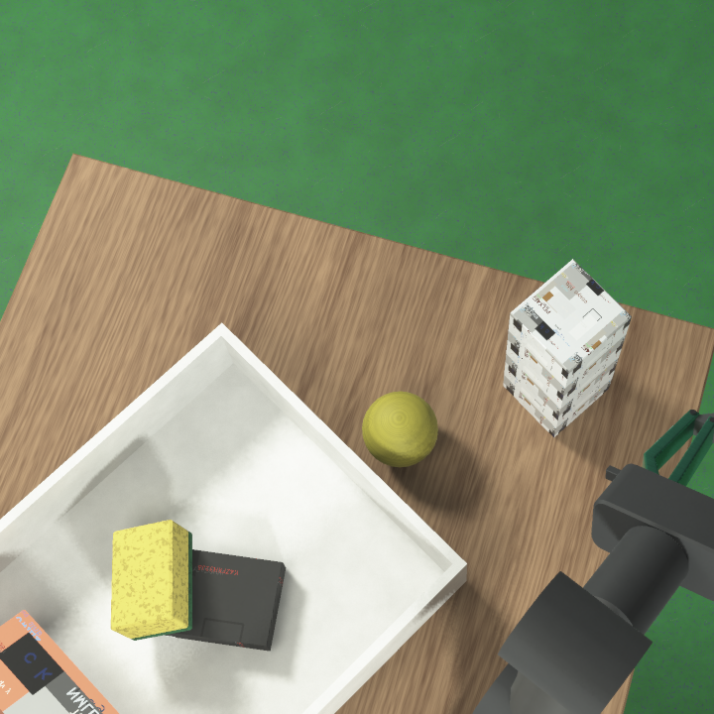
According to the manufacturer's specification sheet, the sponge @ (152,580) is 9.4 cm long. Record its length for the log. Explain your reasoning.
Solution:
True size ≈ 9.4 cm (from the question)
No estimate is needed, so the answer is 9.4 cm.
